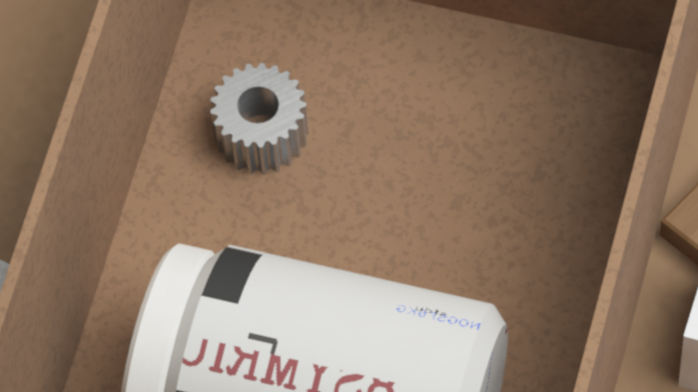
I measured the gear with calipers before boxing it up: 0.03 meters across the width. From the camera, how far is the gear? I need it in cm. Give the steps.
Actual size ≈ 3.0 cm (as stated)
Edges: (213, 123), (306, 114)
Size in the image = √((306 - 213)² + (123 - 114)²) = 93 px
Focal length ≈ 3740 px
Distance = focal length × actual size / size in the image = 3740 × 3.0 / 93 = 120.6 cm
